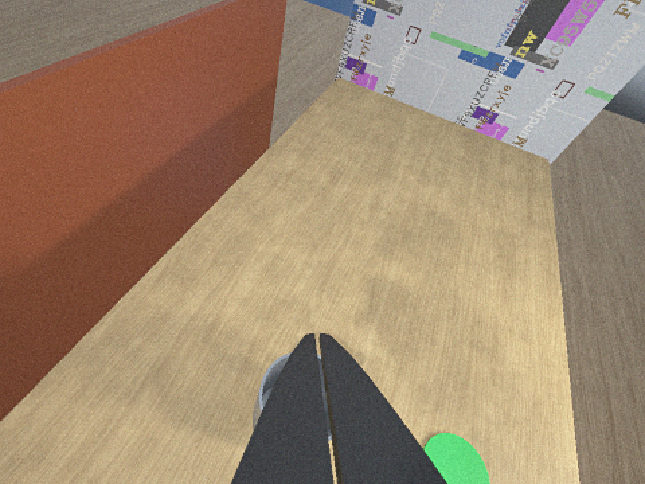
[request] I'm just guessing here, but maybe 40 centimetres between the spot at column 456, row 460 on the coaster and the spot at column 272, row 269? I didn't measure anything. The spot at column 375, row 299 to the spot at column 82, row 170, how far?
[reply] 55.2 centimetres
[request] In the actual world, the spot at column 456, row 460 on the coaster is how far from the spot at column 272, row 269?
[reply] 35.9 centimetres
